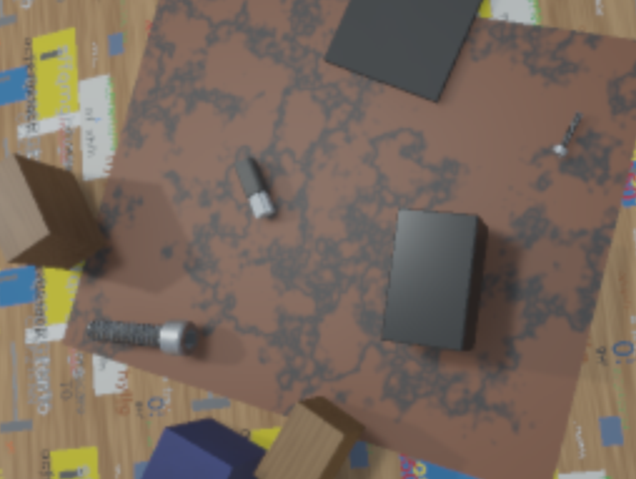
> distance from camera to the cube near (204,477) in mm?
about 400mm
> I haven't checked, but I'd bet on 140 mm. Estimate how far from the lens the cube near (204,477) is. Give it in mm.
about 400mm
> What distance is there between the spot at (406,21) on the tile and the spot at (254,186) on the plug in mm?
about 153mm
